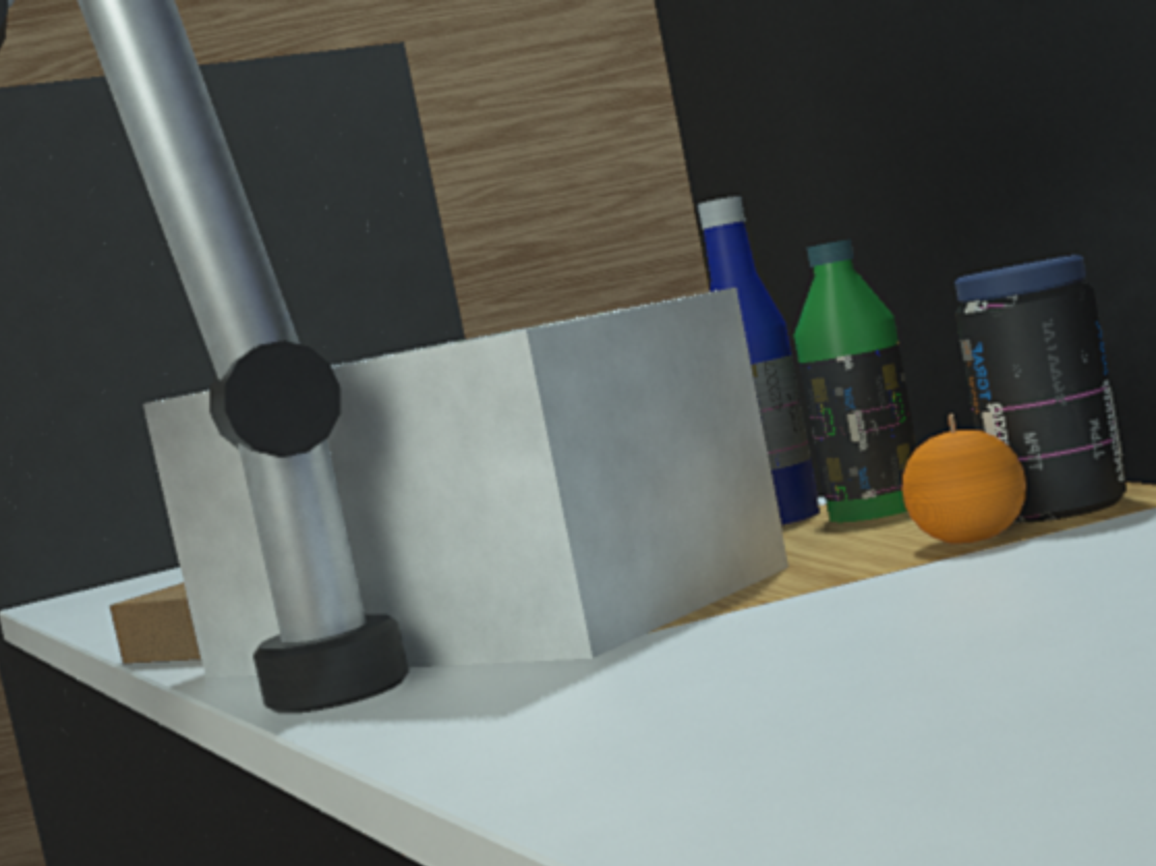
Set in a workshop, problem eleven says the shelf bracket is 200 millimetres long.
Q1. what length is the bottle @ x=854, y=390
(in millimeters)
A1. 185

